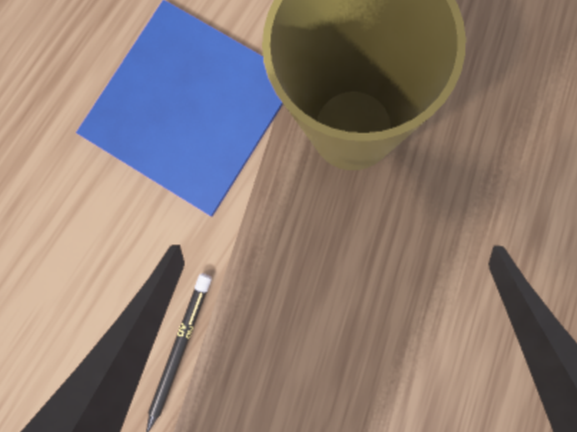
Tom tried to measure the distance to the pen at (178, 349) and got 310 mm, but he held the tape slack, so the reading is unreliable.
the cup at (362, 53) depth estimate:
219 mm
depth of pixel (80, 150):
284 mm
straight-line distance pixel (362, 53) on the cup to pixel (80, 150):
192 mm
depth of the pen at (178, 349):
257 mm
